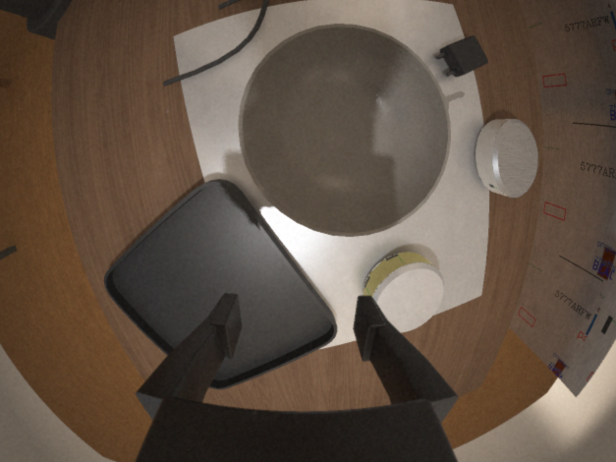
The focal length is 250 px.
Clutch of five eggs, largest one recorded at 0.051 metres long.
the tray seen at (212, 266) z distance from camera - 0.23 metres
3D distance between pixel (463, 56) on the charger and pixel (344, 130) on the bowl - 0.15 metres
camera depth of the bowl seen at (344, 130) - 0.2 metres
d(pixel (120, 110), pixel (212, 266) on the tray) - 0.19 metres
